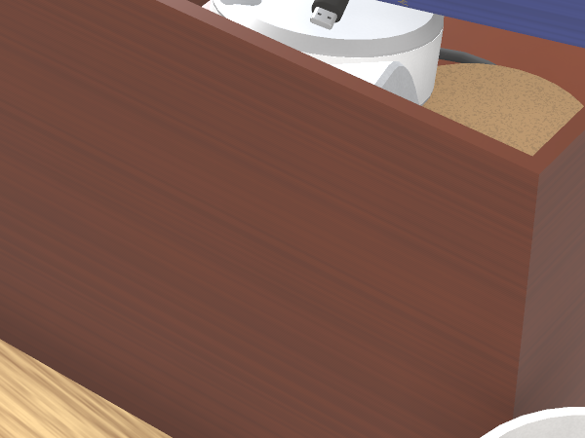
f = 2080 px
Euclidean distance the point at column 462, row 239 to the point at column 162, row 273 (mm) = 121
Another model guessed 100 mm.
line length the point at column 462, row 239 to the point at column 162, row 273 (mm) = 121
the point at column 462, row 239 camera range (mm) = 525
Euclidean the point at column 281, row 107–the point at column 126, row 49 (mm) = 53
